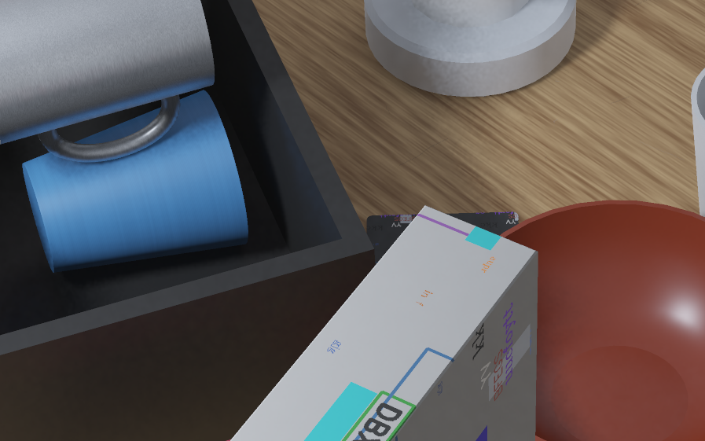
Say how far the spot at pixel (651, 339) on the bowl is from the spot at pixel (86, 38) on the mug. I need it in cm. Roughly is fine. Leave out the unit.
34
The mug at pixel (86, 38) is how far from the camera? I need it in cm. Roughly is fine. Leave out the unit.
115
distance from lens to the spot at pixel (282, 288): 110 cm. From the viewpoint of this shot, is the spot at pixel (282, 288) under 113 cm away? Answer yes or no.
yes
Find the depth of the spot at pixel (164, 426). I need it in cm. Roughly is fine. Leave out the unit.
114
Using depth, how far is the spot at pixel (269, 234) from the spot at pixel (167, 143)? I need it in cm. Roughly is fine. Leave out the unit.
9
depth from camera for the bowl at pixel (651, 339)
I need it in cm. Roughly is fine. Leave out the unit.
120
